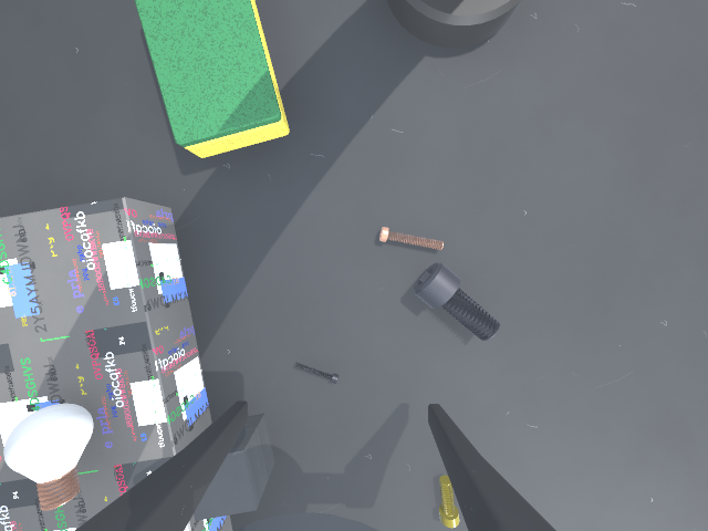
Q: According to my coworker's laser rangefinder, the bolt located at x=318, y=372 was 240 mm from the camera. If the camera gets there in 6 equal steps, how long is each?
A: 40 mm.
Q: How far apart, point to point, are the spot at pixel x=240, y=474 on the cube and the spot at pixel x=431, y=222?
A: 246 mm.
